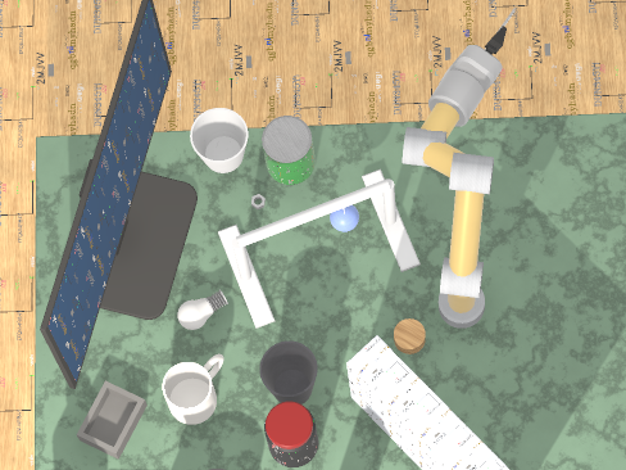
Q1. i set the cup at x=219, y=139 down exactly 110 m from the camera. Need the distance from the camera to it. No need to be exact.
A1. It looks closer to 4.3 m, so I'd double-check that 110 m.

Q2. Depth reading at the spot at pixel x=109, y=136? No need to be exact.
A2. 3.9 m

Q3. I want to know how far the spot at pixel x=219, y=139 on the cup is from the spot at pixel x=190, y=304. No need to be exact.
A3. 0.3 m

